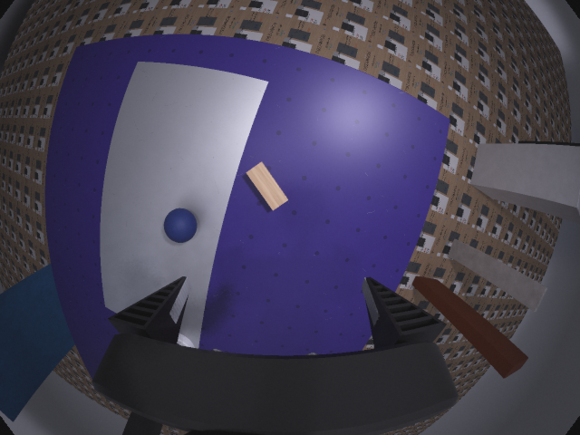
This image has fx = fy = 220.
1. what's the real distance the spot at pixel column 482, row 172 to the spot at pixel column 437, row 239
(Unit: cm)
60.9
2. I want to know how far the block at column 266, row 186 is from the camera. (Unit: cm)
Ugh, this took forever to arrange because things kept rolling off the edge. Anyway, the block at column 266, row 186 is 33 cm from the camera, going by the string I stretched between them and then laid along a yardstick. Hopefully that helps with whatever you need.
33
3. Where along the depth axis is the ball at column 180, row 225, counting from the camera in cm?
29.9
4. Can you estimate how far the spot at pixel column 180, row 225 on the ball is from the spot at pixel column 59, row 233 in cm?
43.5
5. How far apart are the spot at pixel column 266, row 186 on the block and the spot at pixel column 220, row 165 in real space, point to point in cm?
8.5
